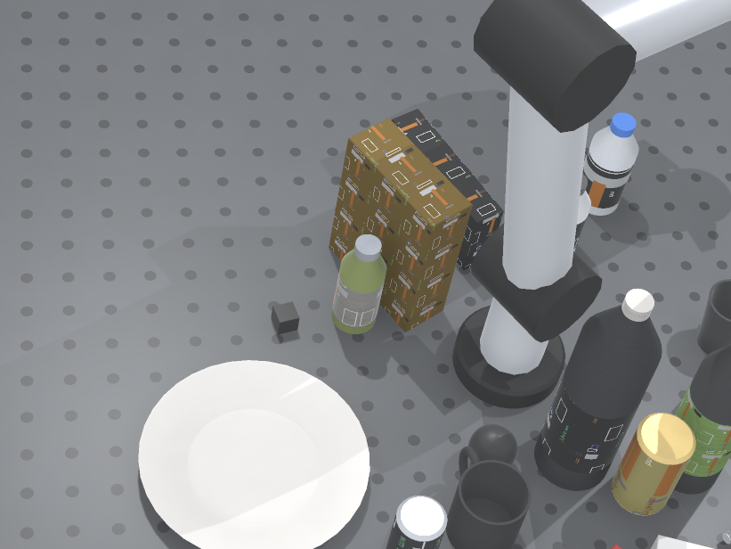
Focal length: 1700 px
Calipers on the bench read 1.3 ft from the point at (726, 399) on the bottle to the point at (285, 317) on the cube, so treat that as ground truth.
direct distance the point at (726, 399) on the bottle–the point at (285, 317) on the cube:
1.3 ft
